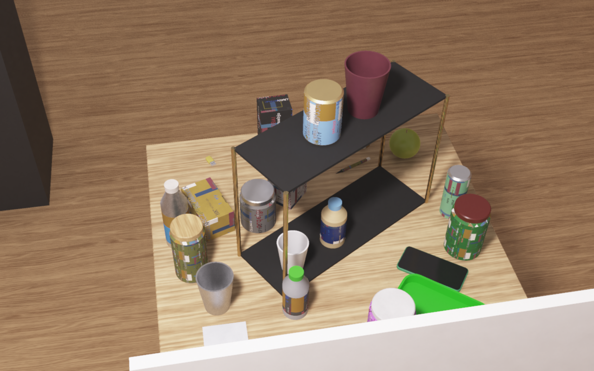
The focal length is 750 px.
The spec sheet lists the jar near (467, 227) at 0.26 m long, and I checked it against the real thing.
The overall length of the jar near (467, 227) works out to 0.26 m.
